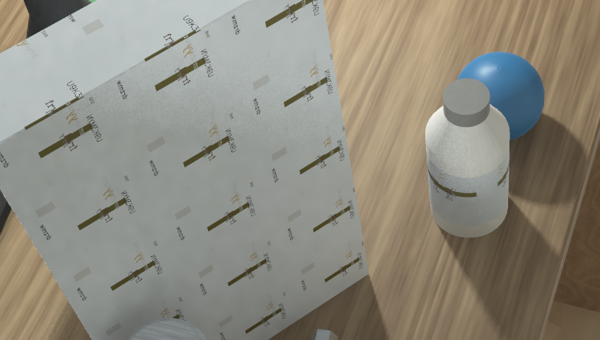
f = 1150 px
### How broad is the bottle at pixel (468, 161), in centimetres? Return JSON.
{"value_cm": 5.4}

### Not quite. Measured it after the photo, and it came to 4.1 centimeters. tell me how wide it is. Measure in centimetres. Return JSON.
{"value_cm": 4.1}

